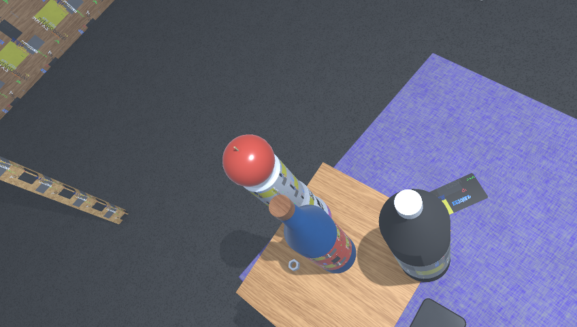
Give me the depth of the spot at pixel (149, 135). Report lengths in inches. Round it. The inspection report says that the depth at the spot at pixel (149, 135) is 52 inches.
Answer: 52 inches.
